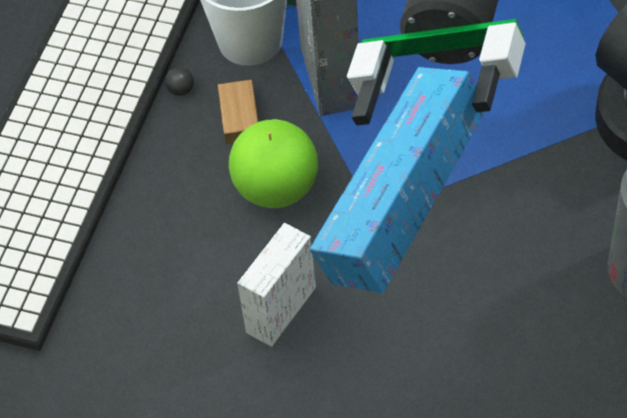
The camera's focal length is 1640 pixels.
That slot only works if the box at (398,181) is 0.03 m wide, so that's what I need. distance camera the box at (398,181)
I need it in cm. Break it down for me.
Physical size ≈ 5.9 cm
Opposite edges: (364, 157), (436, 197)
Apparent size = √((436 − 364)² + (197 − 157)²) = 82 px
Distance from the camera = focal length × physical size / apparent size = 1640 × 5.9 / 82 = 118.0 cm
